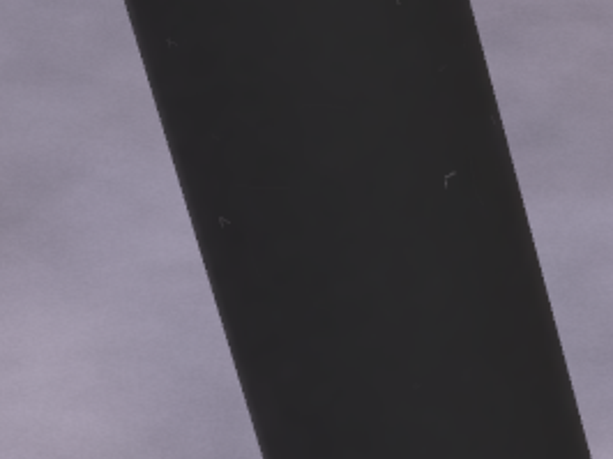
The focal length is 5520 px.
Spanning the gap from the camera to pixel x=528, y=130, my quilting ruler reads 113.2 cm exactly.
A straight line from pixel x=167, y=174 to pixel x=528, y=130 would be 7.7 cm long.
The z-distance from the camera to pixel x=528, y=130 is 113.2 cm.
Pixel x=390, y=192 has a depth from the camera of 66.2 cm.
